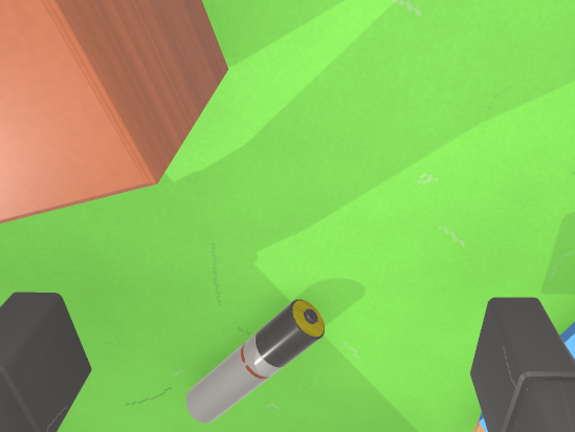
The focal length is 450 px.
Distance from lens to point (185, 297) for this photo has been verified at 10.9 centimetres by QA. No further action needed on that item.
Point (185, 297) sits 10.9 centimetres from the camera.
